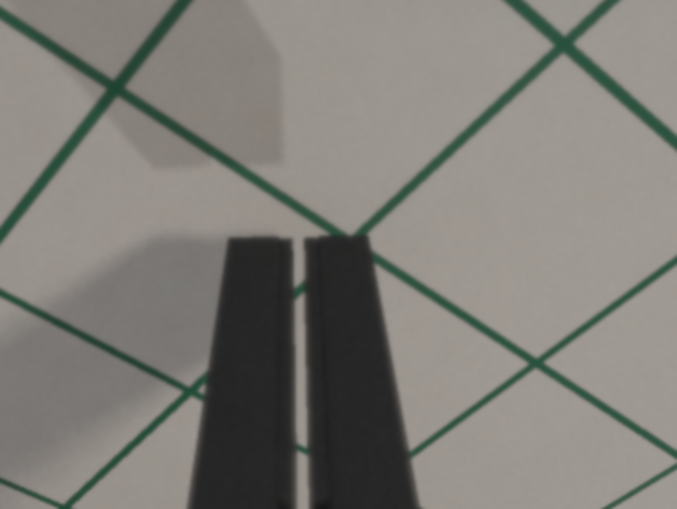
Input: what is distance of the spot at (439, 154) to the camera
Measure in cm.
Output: 9
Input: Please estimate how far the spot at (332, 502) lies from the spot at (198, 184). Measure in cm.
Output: 4
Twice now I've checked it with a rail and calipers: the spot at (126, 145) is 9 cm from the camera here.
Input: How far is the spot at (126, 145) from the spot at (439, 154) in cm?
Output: 3
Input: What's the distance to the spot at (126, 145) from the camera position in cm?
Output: 9
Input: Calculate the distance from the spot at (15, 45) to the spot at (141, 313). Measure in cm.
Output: 4
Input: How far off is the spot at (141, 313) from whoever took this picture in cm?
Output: 11
